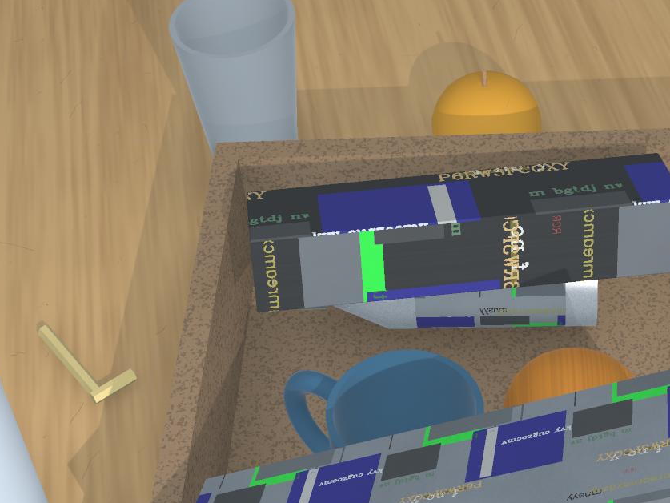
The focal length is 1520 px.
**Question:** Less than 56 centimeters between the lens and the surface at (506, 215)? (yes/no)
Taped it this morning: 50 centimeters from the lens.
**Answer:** Yes

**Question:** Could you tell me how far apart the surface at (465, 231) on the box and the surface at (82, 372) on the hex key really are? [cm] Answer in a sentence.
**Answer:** Between the surface at (465, 231) on the box and the surface at (82, 372) on the hex key, the distance is 16 centimeters.

